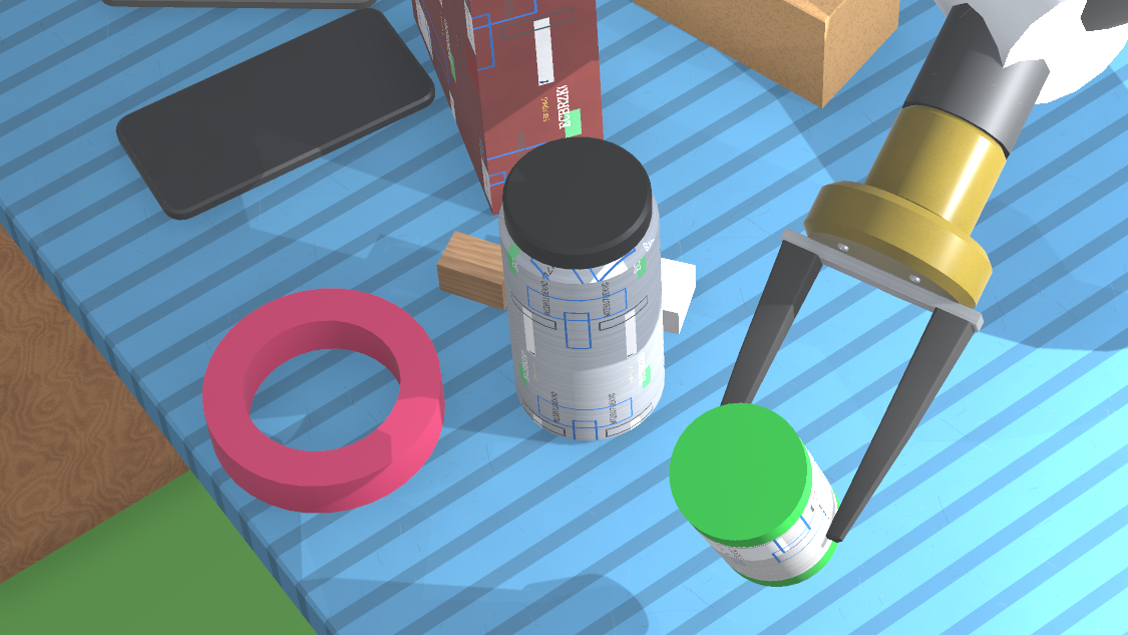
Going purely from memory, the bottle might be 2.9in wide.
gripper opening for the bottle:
2.1in
